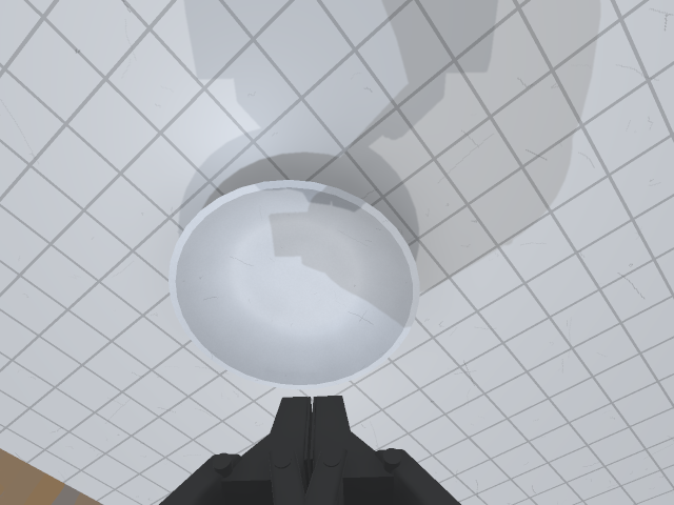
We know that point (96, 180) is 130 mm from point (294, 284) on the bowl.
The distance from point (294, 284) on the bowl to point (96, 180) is 130 mm.
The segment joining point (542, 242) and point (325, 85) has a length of 161 mm.
